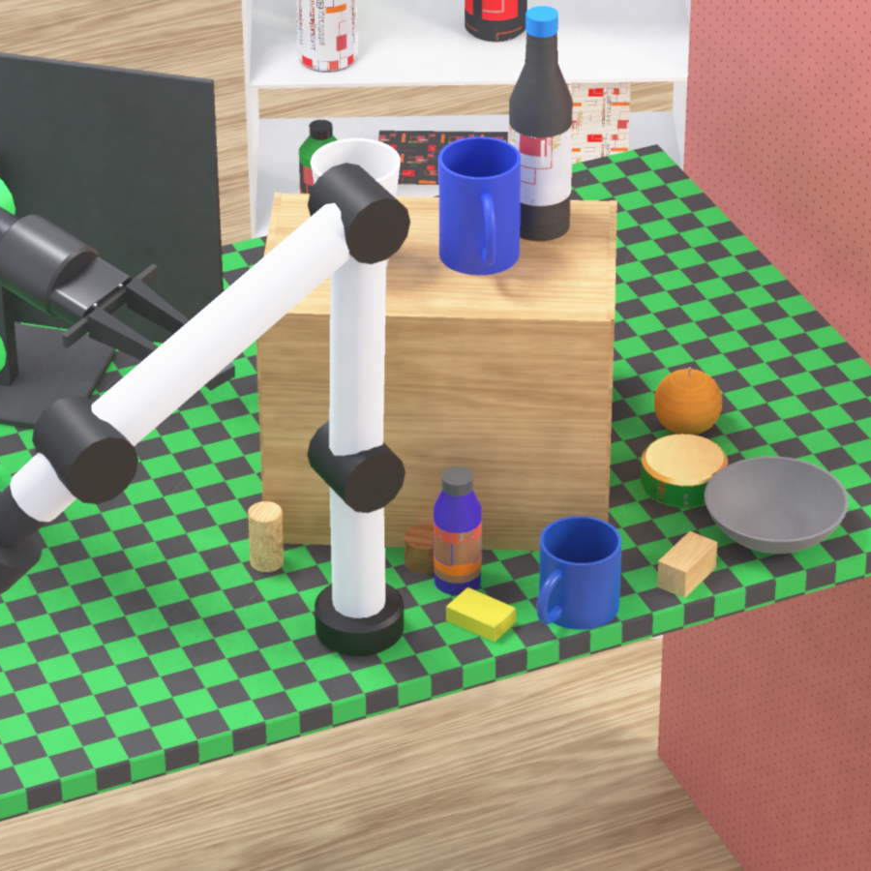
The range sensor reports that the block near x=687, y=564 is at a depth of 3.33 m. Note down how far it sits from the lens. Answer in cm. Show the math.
Depth = 333.0 cm (as stated)
So the depth is 333.0 cm.
